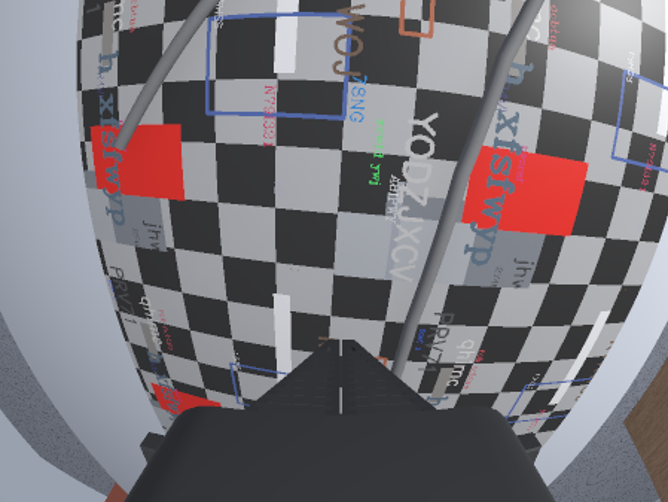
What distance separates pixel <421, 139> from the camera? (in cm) About 11.6 cm.
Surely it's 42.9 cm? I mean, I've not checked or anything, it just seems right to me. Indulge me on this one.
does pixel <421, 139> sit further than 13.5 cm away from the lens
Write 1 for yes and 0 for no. 0
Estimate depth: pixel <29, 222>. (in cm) About 15.8 cm.
